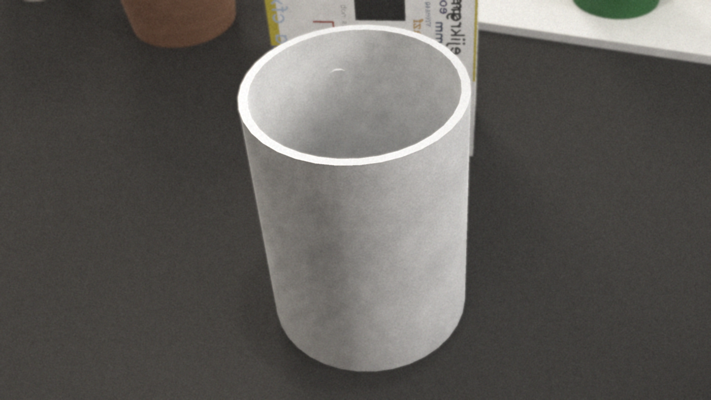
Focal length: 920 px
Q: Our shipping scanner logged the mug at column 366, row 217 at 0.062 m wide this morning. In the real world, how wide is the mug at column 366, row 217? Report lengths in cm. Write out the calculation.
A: Actual span = 6.2 cm (from the question)
No estimate is needed, so the answer is 6.2 cm.
